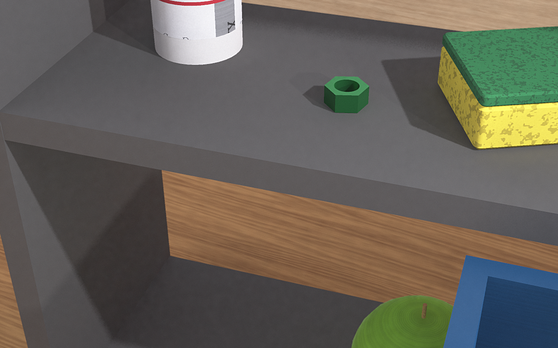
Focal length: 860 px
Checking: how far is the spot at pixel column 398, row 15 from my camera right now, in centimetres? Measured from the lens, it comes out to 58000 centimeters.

58000 centimeters can't be right. It looks like about 298 centimeters.

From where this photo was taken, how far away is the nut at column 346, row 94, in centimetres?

~41.7 centimeters

